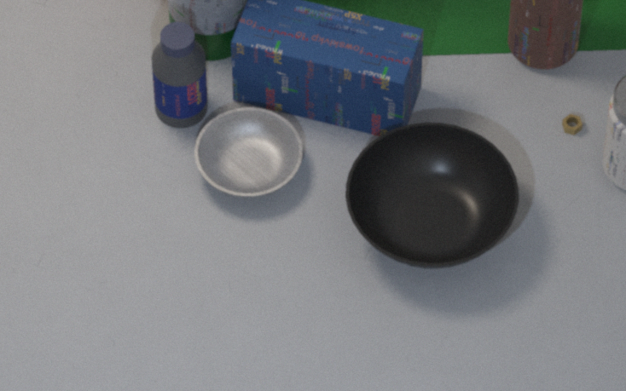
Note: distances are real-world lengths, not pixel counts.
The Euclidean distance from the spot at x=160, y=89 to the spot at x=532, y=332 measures 0.4 m.
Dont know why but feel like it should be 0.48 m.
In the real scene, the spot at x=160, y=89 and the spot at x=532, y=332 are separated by 0.4 m, point to point.
